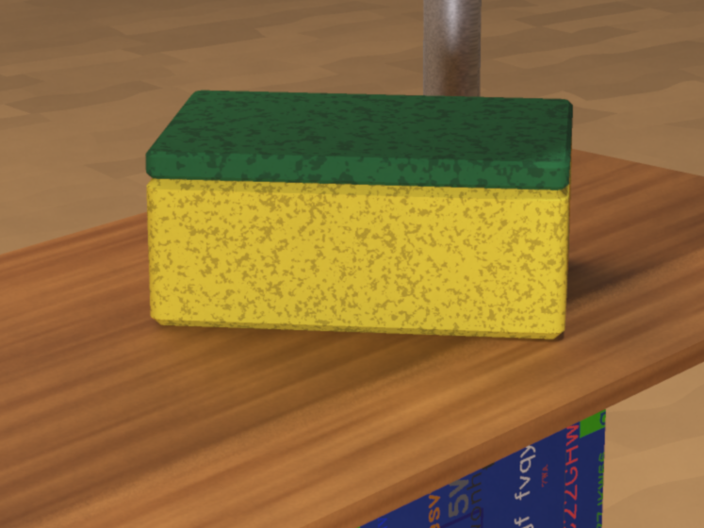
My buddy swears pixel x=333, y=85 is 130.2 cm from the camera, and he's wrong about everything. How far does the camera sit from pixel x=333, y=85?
175.7 cm
